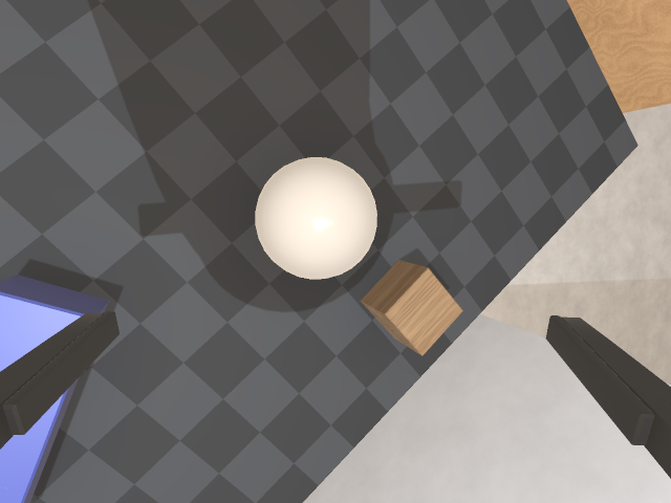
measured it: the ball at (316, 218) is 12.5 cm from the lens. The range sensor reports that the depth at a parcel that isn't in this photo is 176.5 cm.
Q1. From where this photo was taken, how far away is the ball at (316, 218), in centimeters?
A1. The ball at (316, 218) has a depth from the camera of 12.5 cm.

